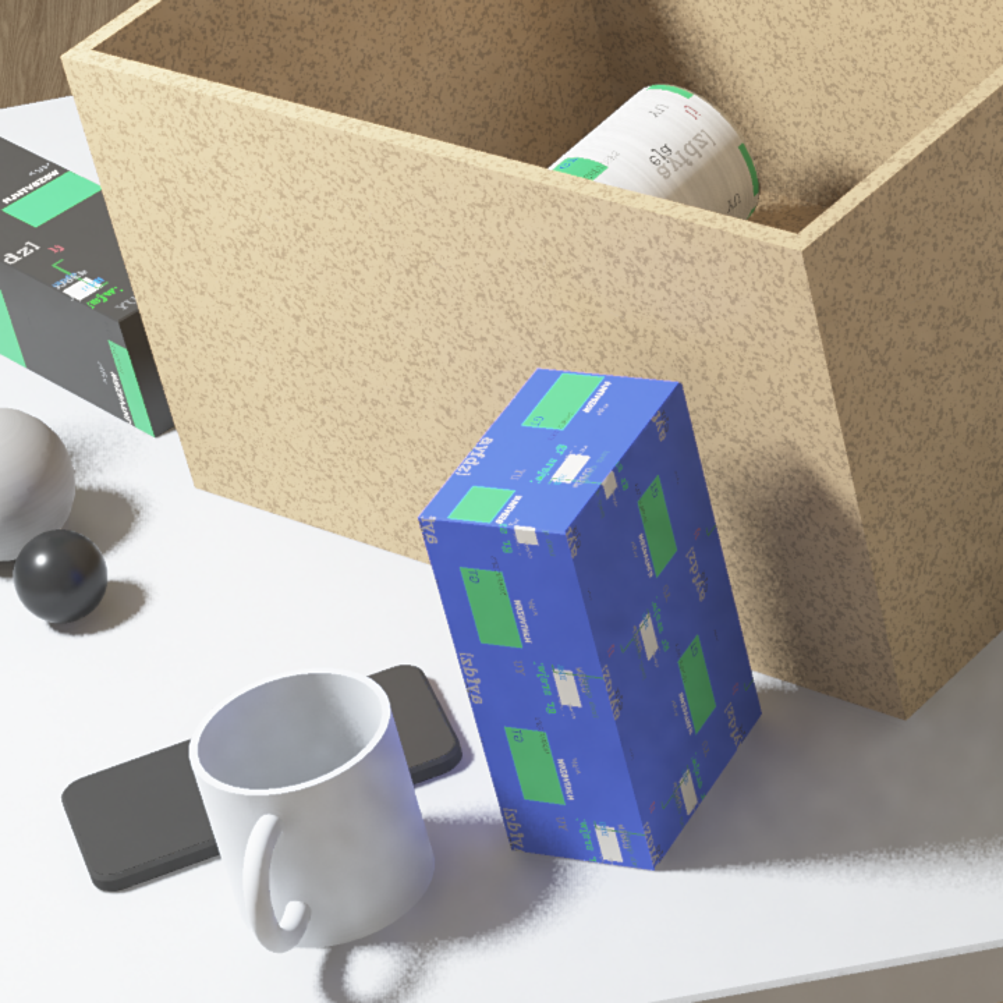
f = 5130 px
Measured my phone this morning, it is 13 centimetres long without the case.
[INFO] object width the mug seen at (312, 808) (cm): 8
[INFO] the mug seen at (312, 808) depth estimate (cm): 193
